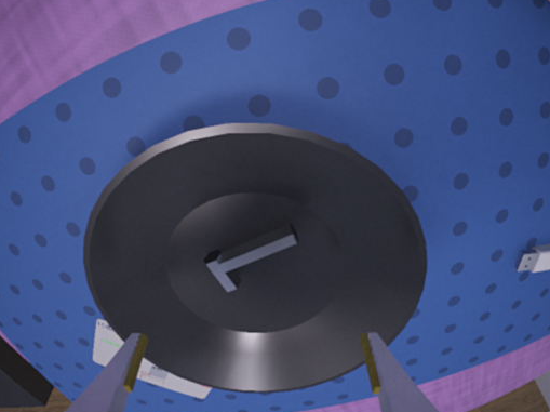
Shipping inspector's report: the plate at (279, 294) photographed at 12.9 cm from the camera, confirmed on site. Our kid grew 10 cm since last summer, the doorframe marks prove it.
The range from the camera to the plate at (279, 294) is 12.9 cm.
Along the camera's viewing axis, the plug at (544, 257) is 12 cm out.
